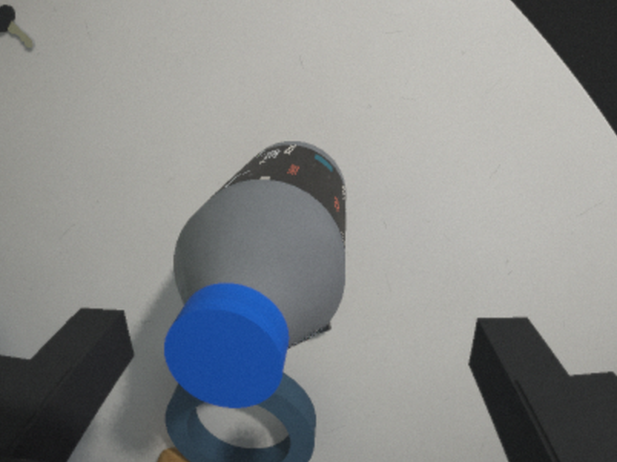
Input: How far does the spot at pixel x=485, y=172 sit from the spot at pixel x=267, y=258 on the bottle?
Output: 6.4 inches.
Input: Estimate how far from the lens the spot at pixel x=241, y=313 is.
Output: 3.8 inches.
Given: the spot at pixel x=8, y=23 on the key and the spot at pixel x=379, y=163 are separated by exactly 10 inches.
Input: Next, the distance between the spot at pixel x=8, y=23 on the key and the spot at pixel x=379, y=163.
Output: 10 inches.
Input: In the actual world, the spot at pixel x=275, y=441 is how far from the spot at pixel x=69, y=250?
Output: 8.2 inches.
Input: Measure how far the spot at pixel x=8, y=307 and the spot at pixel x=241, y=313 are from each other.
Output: 12 inches.
